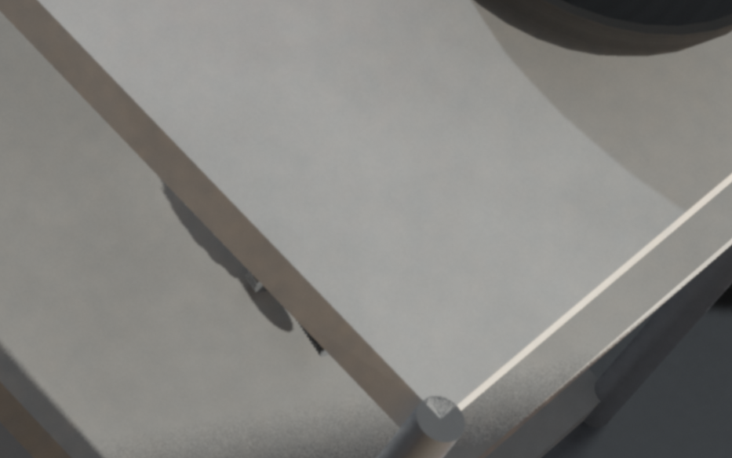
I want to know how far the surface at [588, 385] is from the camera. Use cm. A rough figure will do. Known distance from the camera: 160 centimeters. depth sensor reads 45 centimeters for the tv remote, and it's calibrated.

160 centimeters

